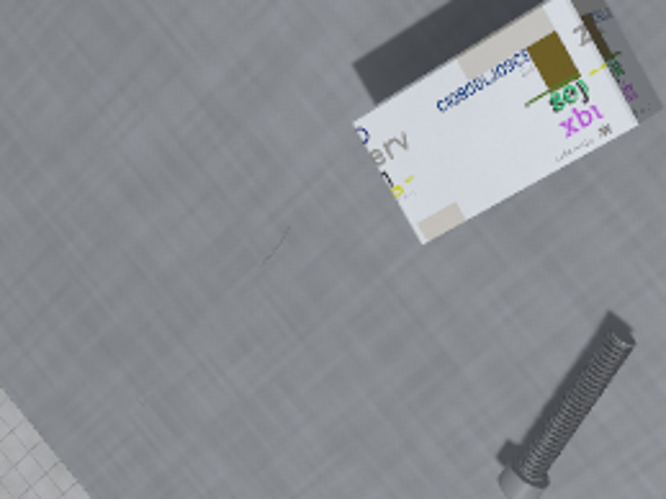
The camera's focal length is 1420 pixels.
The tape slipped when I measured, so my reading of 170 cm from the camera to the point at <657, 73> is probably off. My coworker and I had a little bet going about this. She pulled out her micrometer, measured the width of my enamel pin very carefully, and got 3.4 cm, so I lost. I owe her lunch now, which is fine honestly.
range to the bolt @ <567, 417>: 36.3 cm
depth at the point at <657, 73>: 34.1 cm
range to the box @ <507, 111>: 33.2 cm
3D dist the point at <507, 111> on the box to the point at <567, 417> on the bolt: 8.5 cm
